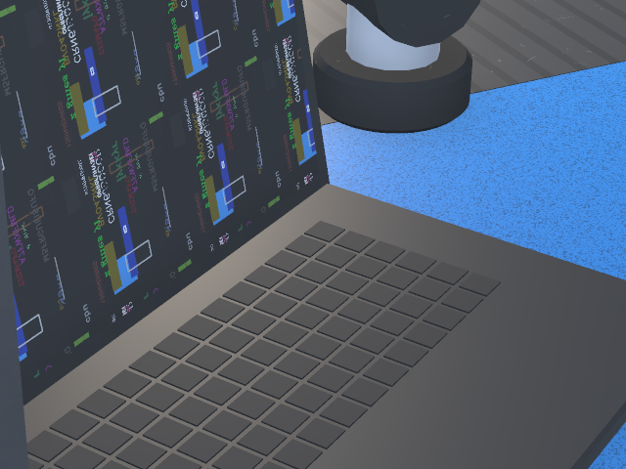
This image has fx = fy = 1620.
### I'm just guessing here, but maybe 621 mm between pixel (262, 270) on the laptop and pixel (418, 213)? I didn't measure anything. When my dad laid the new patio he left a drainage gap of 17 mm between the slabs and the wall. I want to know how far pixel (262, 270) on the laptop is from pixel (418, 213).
106 mm.

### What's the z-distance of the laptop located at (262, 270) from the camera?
845 mm.

